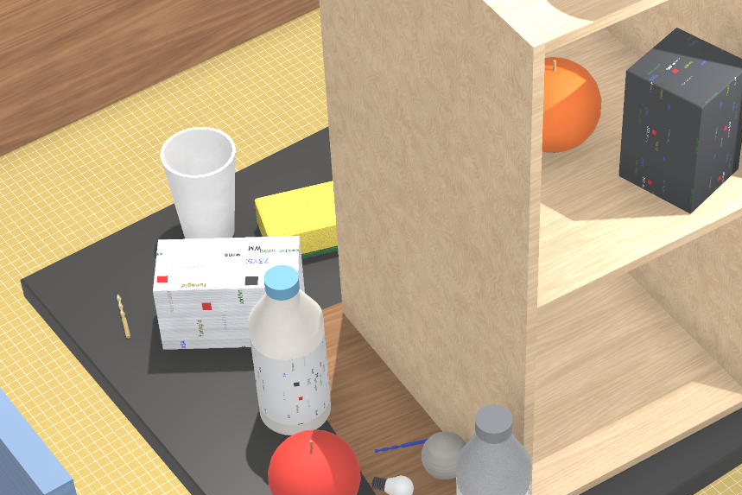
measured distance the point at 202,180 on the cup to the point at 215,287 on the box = 0.4 feet.
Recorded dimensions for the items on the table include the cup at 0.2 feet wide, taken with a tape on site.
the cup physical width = 0.2 feet.
